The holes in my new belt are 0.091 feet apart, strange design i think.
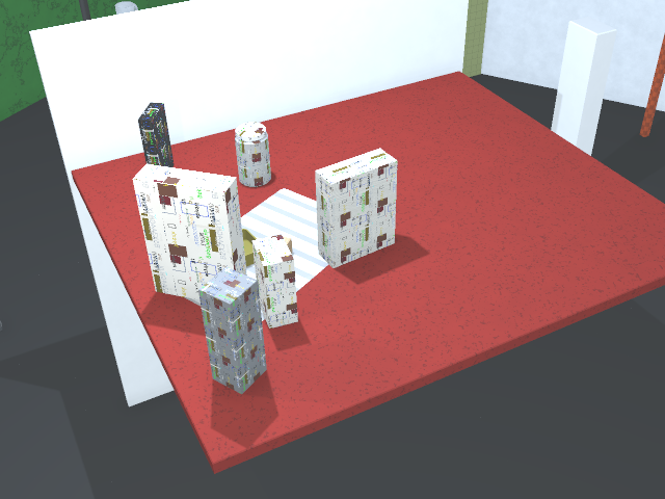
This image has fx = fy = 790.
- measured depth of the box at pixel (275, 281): 5 feet
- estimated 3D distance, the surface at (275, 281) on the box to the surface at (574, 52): 6 feet
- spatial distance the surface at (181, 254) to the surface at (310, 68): 3 feet
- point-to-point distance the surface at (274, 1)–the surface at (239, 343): 4 feet
